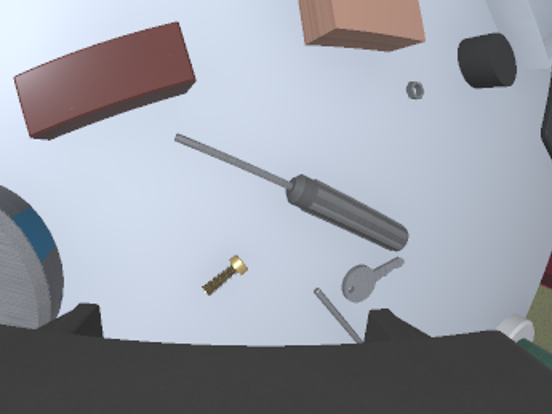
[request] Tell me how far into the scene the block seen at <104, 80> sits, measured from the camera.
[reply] 100 millimetres
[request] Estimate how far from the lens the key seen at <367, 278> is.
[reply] 188 millimetres
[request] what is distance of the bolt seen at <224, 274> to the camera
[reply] 152 millimetres
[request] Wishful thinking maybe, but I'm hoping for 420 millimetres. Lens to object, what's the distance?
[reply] 152 millimetres
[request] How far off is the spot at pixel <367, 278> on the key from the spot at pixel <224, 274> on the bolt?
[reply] 83 millimetres
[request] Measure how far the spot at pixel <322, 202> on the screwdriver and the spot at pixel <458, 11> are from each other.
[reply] 177 millimetres
